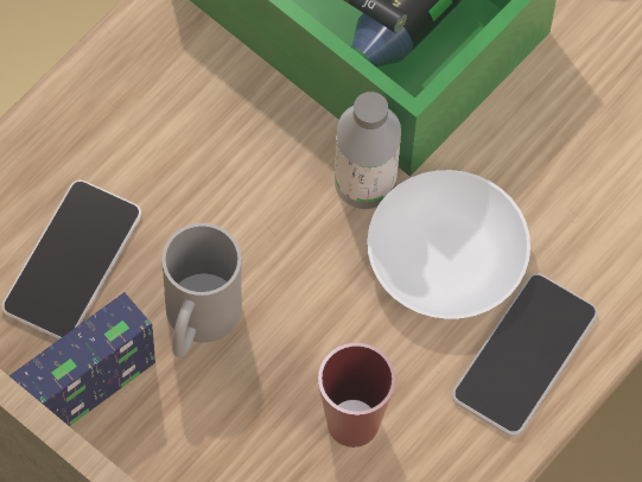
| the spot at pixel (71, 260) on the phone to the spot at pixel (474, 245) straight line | 0.36 metres |
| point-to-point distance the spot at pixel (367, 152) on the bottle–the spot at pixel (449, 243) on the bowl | 0.14 metres |
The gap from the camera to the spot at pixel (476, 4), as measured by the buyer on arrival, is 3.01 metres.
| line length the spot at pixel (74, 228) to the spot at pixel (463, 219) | 0.38 metres |
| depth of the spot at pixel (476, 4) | 3.01 metres |
